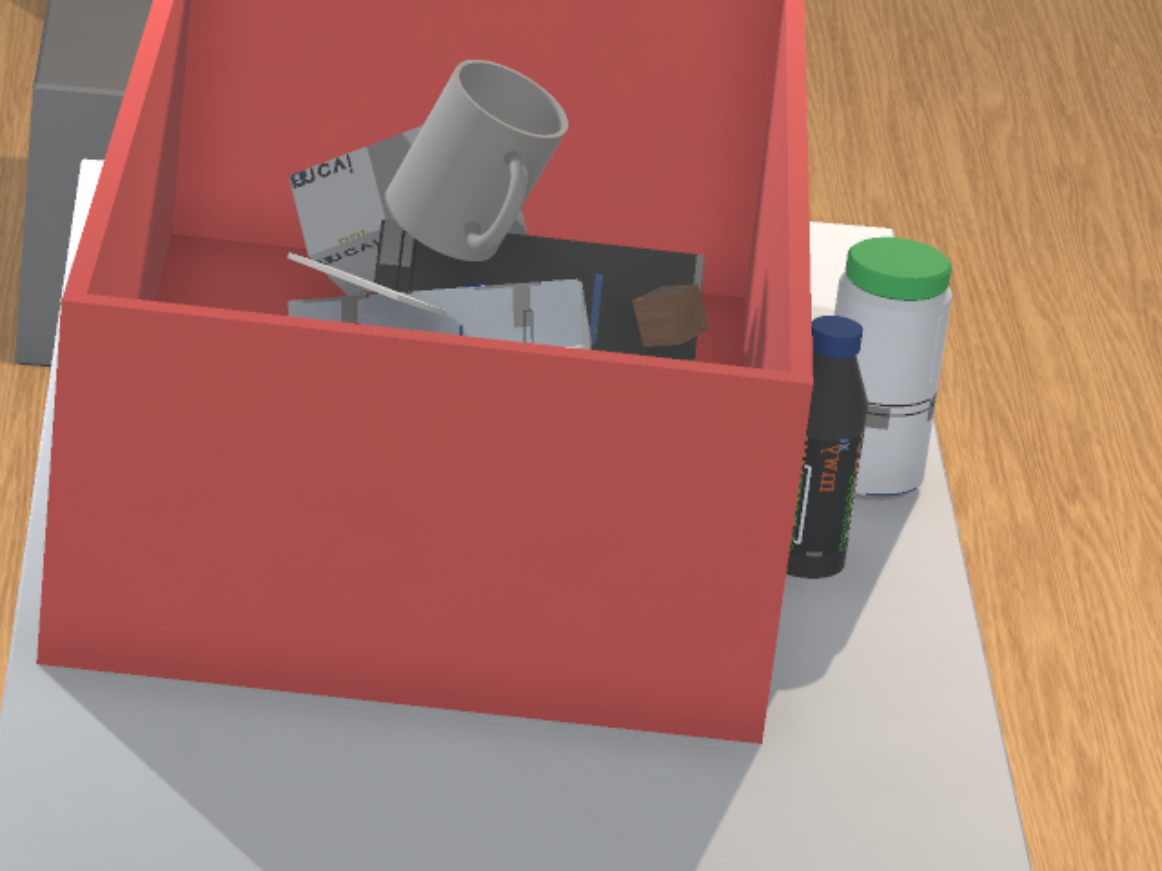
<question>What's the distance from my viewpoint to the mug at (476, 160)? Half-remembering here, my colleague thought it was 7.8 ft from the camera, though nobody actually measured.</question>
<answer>9.8 ft</answer>
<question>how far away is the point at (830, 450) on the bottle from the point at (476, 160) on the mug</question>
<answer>0.9 ft</answer>
